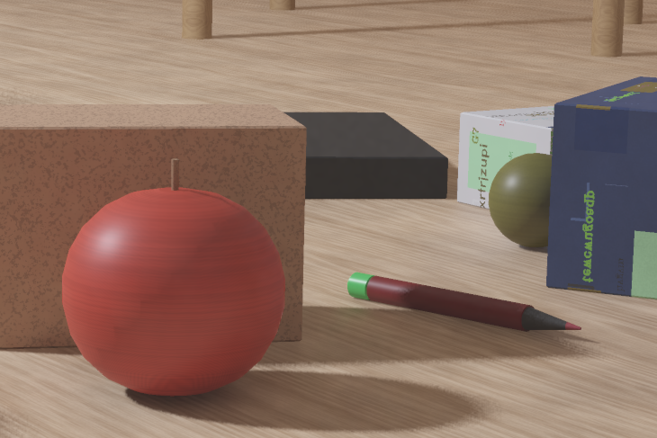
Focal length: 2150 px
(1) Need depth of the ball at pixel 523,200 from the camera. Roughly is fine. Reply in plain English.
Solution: Its depth is about 97 centimeters.
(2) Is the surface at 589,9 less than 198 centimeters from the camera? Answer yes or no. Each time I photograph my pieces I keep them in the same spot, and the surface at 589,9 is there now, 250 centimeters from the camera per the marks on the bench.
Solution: no
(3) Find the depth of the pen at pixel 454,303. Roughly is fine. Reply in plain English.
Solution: Depth: 84 centimeters.
